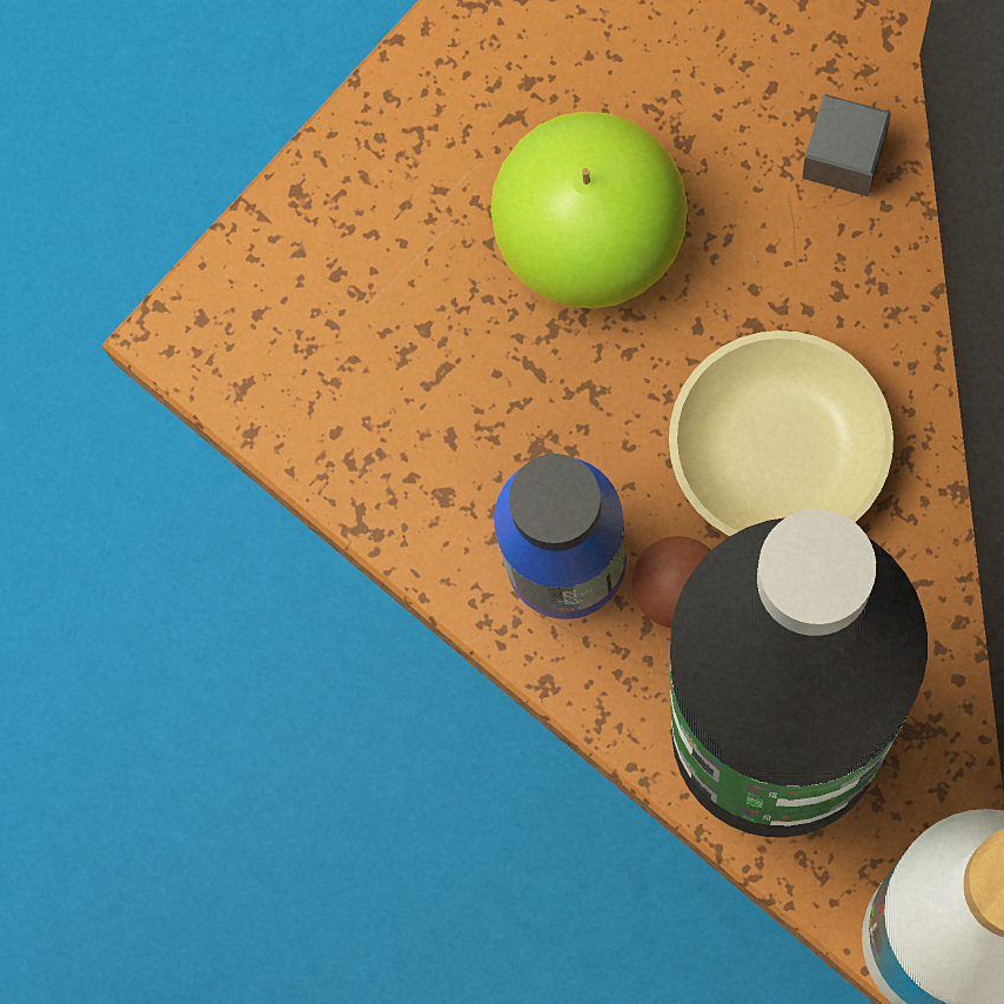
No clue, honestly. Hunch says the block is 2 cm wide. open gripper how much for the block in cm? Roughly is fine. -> 3
